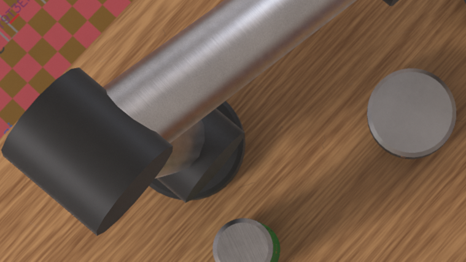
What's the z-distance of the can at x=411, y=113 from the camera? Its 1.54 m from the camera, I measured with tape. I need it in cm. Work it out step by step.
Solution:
Distance from the camera: about 154.0 cm (from the question)
There's nothing to calculate: the depth is 154.0 cm.
